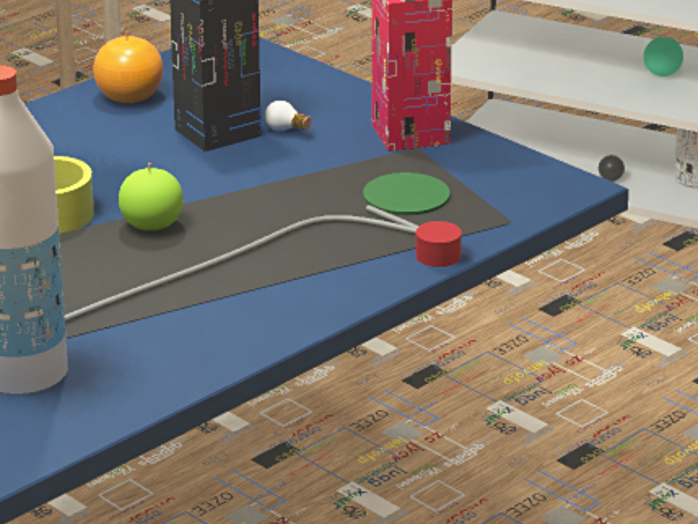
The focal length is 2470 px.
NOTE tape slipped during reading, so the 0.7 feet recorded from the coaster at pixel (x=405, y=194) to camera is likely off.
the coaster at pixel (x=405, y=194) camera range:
8.8 feet
